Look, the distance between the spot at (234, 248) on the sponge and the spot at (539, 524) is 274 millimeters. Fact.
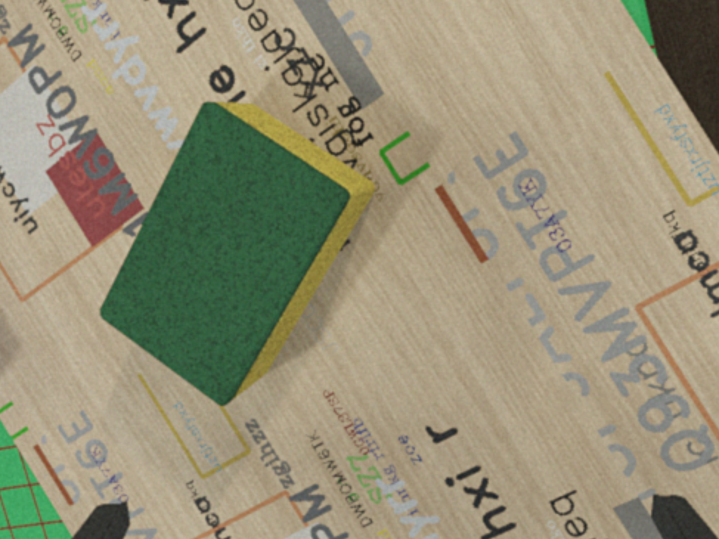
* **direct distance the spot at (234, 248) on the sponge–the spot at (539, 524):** 274 millimeters
